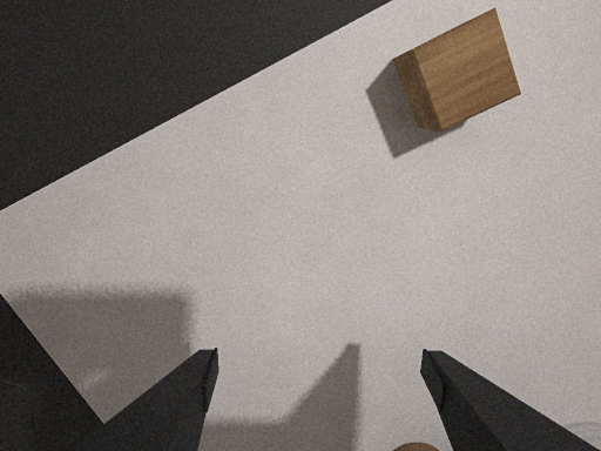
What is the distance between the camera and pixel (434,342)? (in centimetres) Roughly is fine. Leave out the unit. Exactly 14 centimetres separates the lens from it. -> 14
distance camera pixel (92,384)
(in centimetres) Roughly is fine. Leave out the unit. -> 15
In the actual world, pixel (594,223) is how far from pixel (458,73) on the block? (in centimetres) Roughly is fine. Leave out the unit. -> 7
